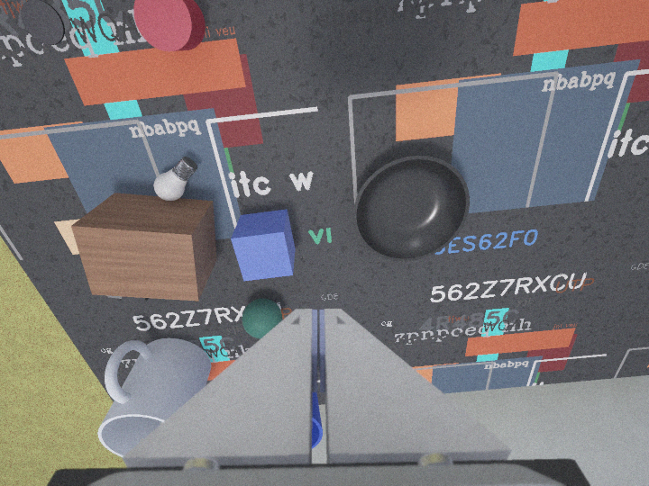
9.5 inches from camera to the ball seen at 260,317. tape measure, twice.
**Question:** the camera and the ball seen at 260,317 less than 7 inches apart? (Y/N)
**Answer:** N

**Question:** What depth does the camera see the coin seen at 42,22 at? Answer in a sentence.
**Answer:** The camera is 6.7 inches from the coin seen at 42,22.

